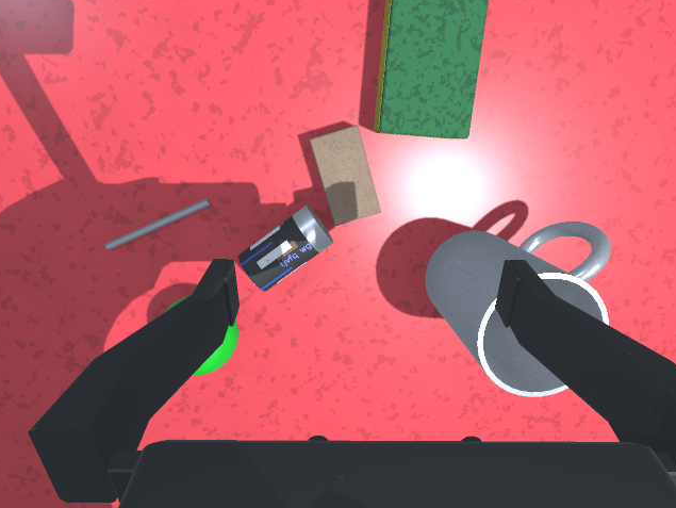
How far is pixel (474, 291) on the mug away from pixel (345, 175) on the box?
Close to 11.5 centimeters.
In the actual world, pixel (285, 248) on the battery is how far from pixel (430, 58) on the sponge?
My estimate is 15.4 centimeters.
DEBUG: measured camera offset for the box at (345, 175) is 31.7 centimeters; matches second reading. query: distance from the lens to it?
31.7 centimeters from the camera.
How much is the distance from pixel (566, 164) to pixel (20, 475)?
It comes to 50.3 centimeters.
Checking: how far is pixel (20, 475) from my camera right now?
That's 38.1 centimeters.
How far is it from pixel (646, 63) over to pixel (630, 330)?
It comes to 20.8 centimeters.
